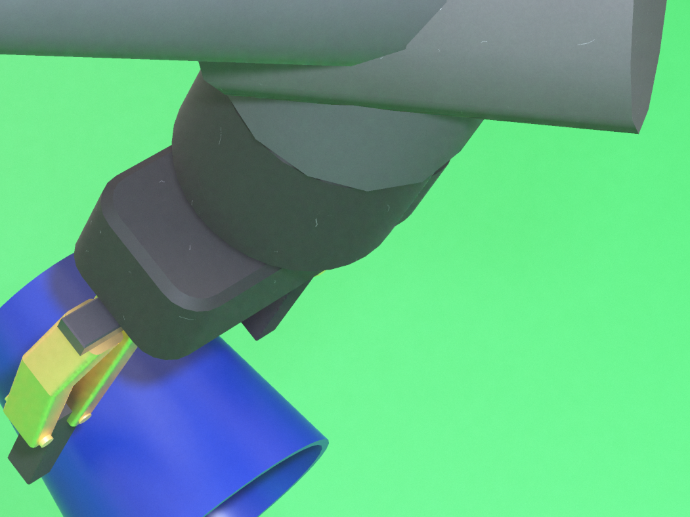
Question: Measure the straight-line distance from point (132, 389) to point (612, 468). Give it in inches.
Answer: 31.2 inches

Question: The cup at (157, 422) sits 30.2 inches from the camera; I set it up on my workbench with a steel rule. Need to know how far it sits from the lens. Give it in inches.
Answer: 30.2 inches

